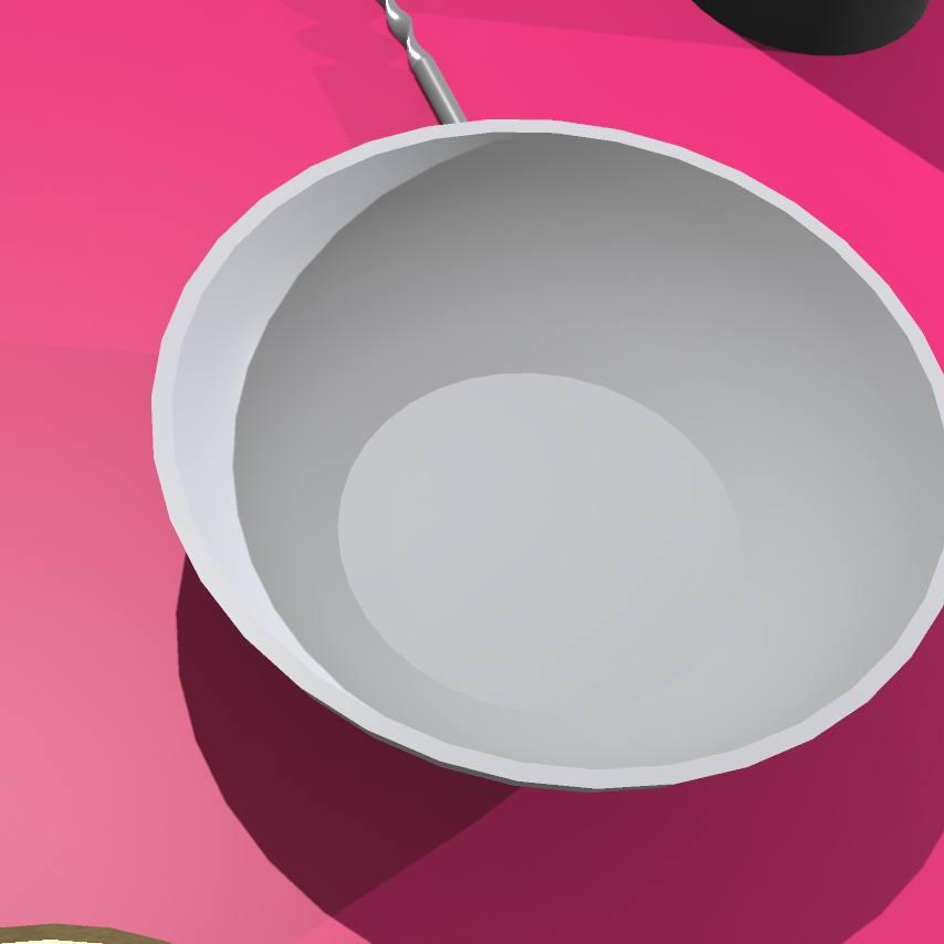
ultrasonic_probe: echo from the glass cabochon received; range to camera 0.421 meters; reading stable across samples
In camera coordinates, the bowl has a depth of 0.384 meters.
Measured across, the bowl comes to 0.127 meters.
